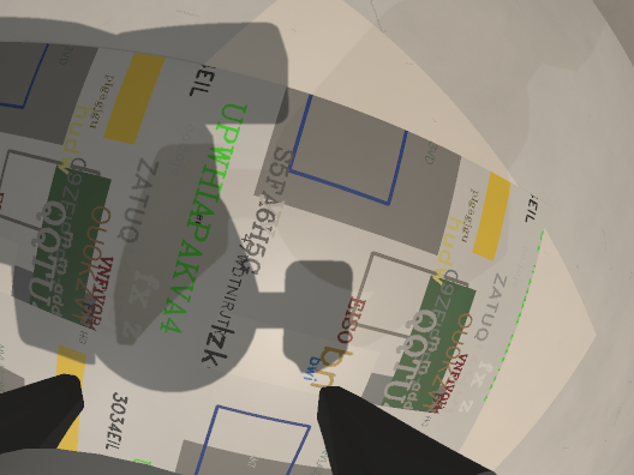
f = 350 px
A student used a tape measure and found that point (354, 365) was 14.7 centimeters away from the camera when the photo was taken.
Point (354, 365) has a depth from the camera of 14.7 centimeters.
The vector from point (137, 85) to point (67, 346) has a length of 12.1 centimeters.
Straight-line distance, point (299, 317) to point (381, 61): 11.9 centimeters.
